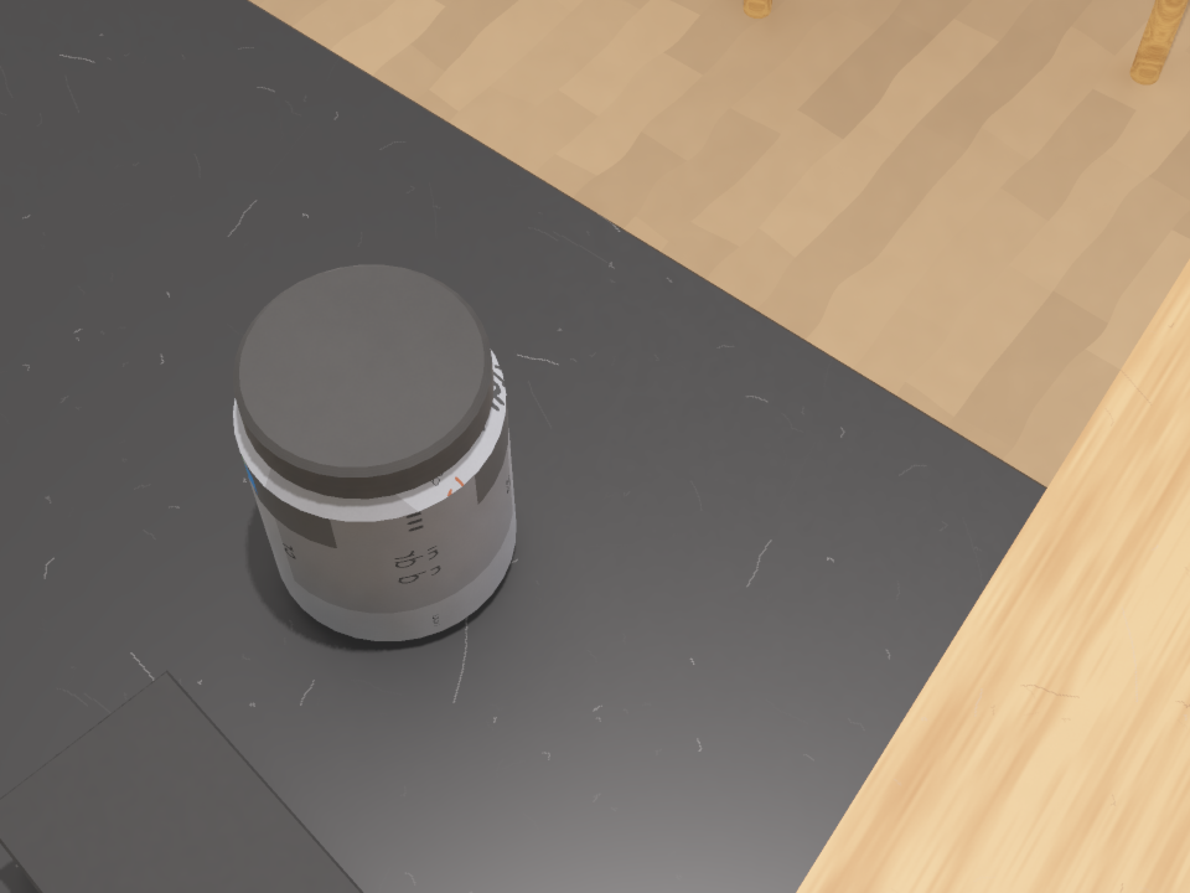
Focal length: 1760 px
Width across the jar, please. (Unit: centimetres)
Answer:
The width across the jar works out to 7.3 centimeters.
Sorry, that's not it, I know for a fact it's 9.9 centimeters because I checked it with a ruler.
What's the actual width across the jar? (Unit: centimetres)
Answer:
Width-wise, the jar comes in at 9.9 centimeters.
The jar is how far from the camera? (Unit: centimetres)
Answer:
In camera coordinates, the jar has a depth of 63 centimeters.
